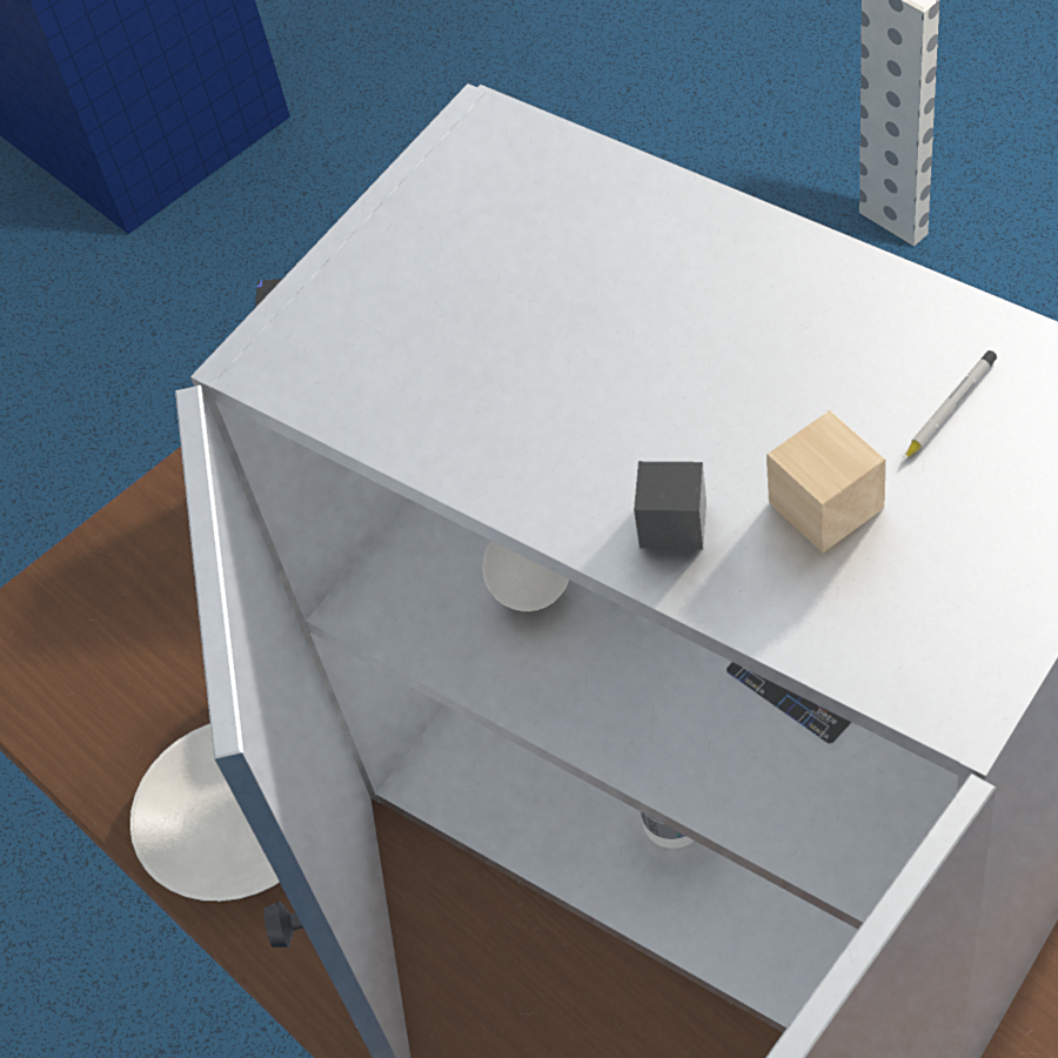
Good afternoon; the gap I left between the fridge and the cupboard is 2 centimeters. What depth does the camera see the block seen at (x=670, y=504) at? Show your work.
True span ≈ 3.6 cm
Edge pixels: (634, 504), (705, 504)
Apparent span = 705 - 634 = 71 px
Focal length ≈ 2040 px
Depth = focal length · true span / apparent span = 2040 · 3.6 / 71 = 103.4 cm
